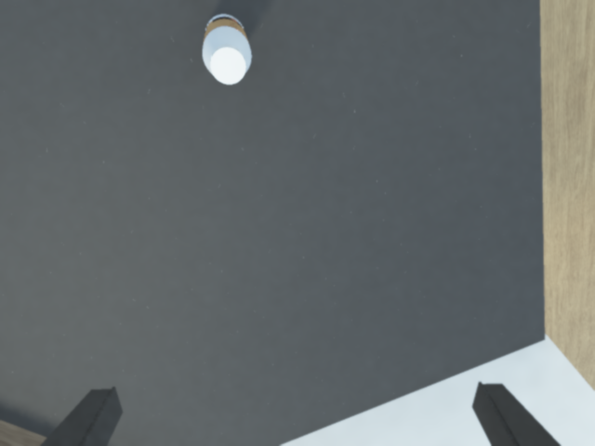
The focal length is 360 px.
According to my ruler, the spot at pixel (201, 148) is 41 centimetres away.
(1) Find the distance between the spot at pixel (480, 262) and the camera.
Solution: 61.8 centimetres
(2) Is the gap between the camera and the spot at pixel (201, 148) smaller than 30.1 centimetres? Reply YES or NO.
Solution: NO
